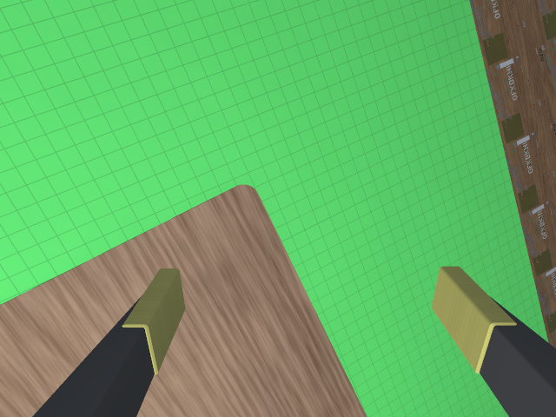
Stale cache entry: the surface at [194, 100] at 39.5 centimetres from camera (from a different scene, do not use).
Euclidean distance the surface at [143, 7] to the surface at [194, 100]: 6.4 centimetres
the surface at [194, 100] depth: 21.3 centimetres
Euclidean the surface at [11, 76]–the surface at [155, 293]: 18.2 centimetres
